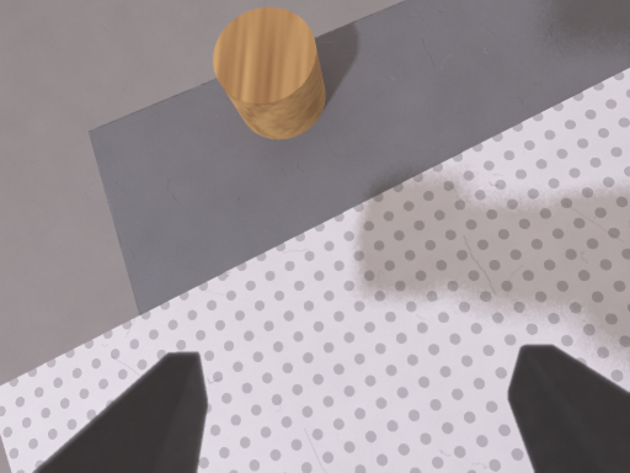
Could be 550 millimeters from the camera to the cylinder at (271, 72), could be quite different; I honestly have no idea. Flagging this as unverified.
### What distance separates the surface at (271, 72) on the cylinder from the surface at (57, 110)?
1249 millimeters

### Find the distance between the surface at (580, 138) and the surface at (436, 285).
76 millimeters

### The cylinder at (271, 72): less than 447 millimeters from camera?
yep

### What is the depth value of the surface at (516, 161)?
175 millimeters

